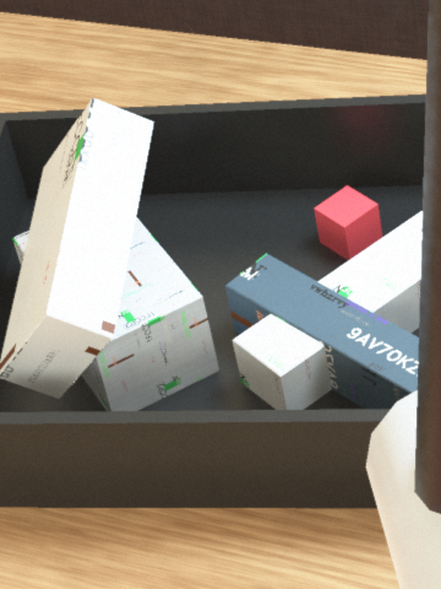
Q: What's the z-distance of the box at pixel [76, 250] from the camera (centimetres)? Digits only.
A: 117.8
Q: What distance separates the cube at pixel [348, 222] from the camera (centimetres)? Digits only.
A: 129.5
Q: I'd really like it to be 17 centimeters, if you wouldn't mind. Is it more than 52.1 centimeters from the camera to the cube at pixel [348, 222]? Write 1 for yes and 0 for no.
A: 1
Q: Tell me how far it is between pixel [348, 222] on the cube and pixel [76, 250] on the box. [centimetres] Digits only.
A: 20.9
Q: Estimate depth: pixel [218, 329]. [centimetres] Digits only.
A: 128.5
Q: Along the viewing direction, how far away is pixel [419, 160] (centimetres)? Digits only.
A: 134.3
